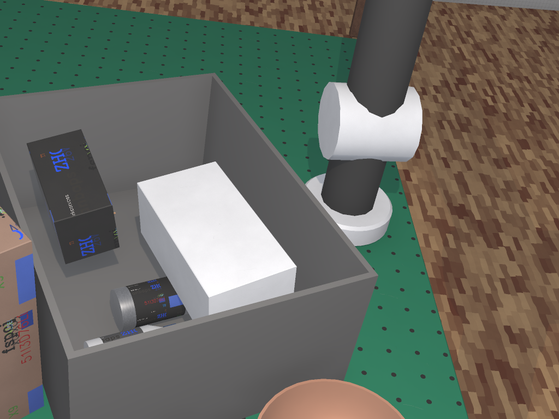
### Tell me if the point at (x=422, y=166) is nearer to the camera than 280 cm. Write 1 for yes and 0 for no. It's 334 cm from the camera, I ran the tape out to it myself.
0

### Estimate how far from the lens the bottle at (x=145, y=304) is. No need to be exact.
Around 103 cm

